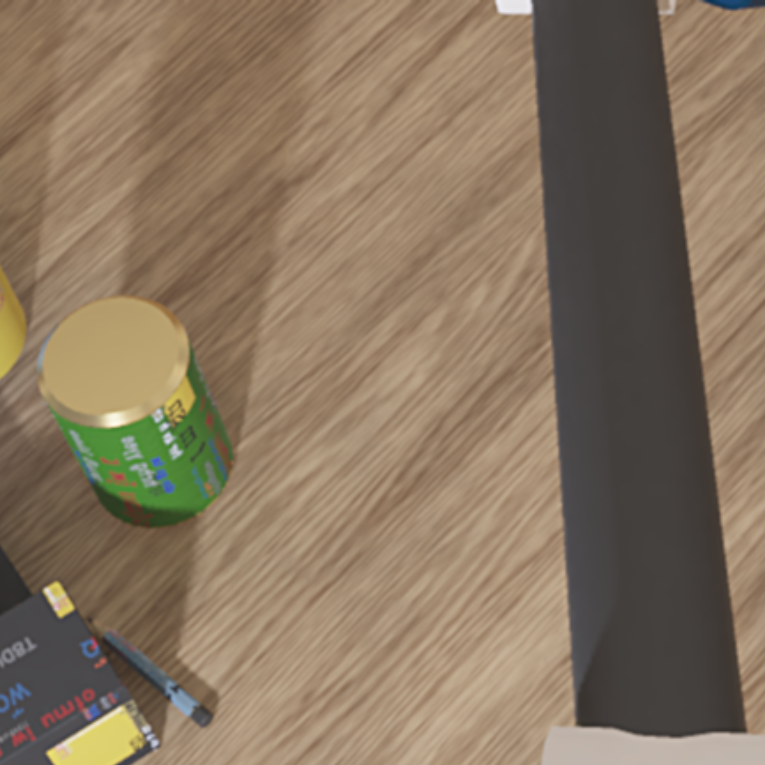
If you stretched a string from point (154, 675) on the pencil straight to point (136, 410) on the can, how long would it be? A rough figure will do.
approx. 14 centimeters
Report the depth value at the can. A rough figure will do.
approx. 110 centimeters
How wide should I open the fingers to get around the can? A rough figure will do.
approx. 7 centimeters
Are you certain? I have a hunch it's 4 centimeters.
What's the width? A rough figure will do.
approx. 7 centimeters
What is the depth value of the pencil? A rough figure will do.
approx. 114 centimeters
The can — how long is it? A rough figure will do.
approx. 12 centimeters
